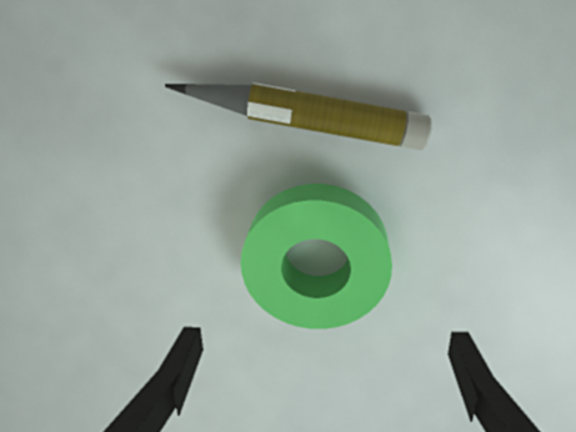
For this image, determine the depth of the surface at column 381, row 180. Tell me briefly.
Somewhere near 20.6 cm.
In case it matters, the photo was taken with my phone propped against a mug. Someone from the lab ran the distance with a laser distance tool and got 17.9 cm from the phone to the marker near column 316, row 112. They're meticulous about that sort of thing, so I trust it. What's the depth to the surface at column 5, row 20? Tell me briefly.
Depth: 19.1 cm.
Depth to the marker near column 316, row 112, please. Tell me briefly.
17.9 cm, going by the figure you gave.
